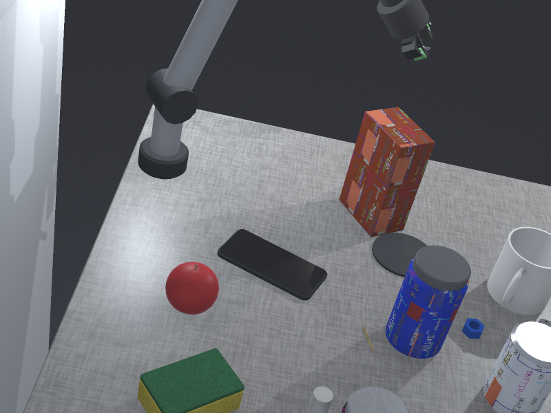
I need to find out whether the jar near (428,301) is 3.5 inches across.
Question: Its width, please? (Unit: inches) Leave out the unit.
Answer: 3

